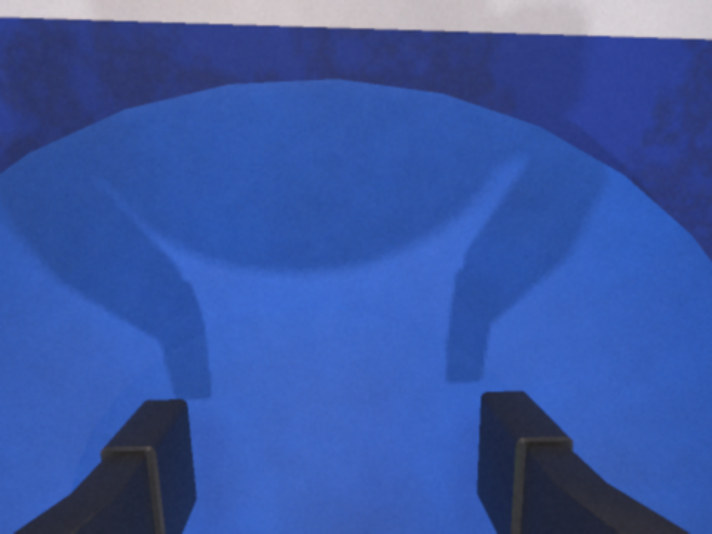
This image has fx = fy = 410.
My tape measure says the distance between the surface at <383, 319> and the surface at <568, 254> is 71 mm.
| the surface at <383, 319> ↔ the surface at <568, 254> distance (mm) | 71 |
